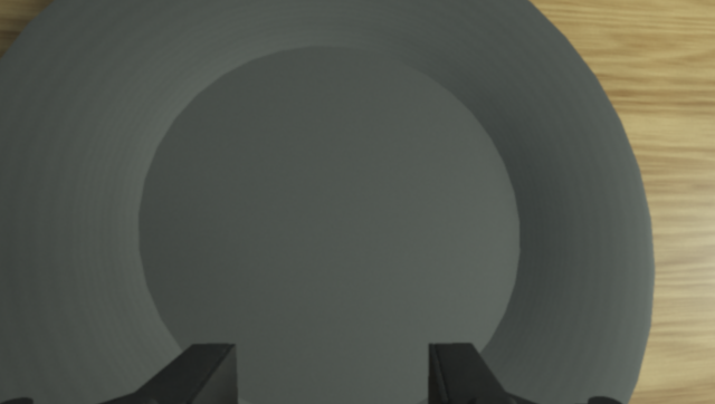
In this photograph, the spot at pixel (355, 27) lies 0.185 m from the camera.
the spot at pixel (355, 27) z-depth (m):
0.185
